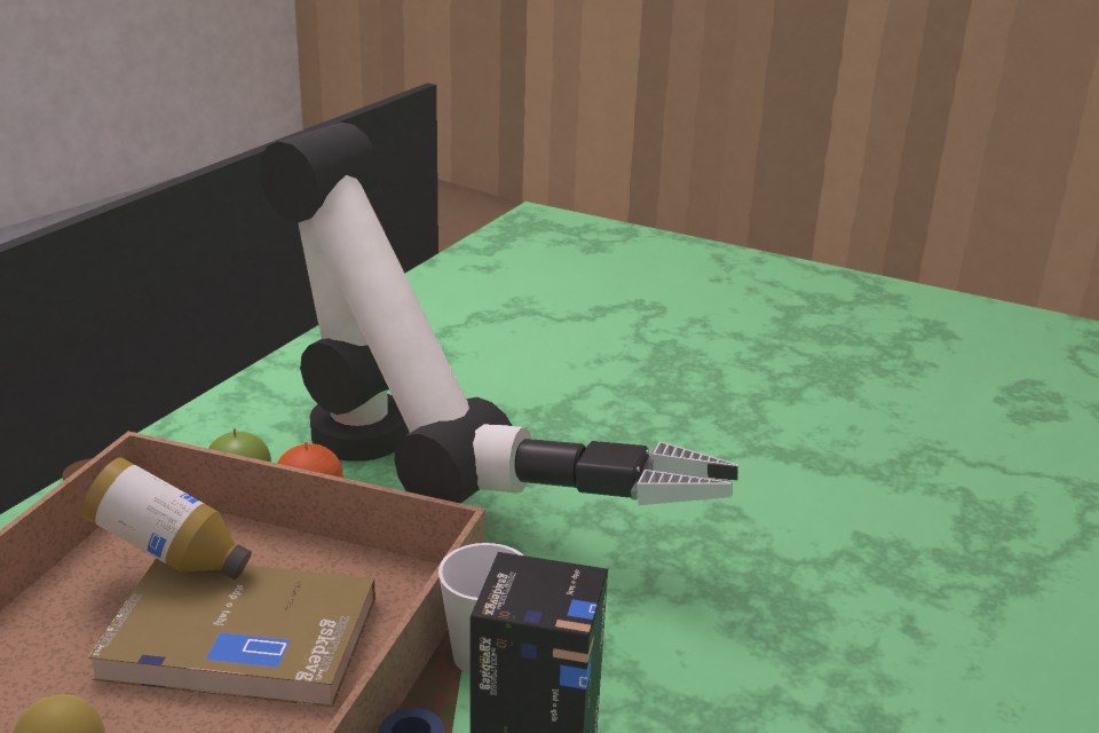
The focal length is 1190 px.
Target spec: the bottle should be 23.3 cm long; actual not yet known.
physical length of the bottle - 15.6 cm
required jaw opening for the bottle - 6.2 cm
